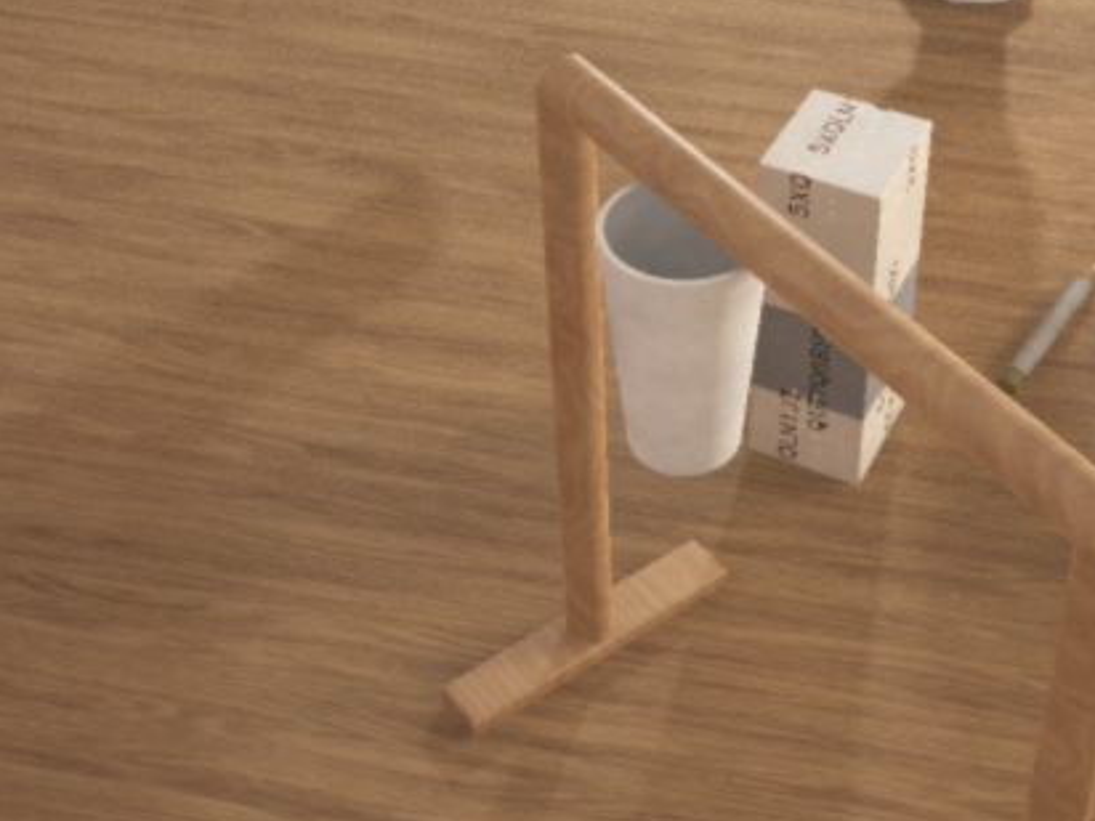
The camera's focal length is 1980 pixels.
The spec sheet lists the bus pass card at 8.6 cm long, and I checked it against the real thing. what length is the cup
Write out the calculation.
Distance ≈ 79.5 cm
Opposite edges: (670, 208), (711, 468)
Span in pixels = sqrt((711 - 670)^2 + (468 - 208)^2) = 263 px
Real span = distance * span in pixels / focal length = 79.5 * 263 / 1980 = 10.6 cm
